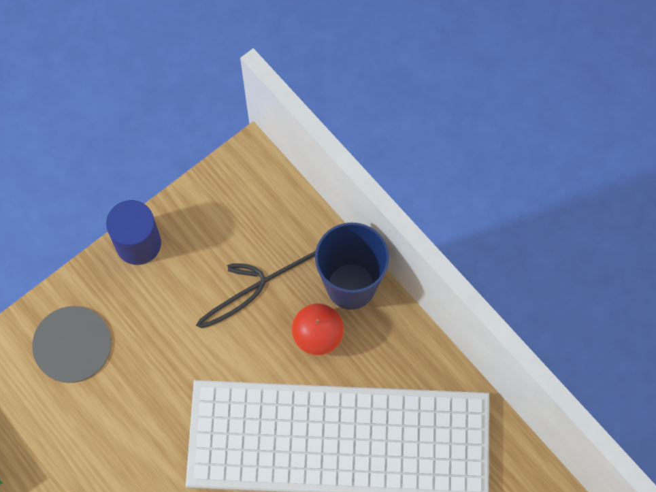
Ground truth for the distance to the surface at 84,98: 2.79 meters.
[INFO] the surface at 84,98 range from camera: 2.79 meters
